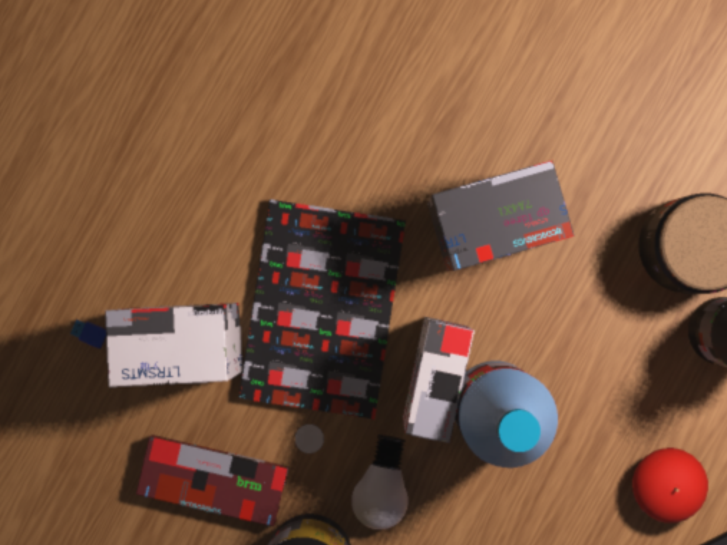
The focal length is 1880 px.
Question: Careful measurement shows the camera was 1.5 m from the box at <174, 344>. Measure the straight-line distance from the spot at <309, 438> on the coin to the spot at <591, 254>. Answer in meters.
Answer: It comes to 0.3 m.

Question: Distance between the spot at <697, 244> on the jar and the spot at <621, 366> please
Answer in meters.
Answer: It comes to 0.17 m.

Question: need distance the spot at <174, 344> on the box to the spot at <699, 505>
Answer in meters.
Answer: 0.47 m

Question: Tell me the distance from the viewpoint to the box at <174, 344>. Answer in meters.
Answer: 1.5 m, as you mentioned.

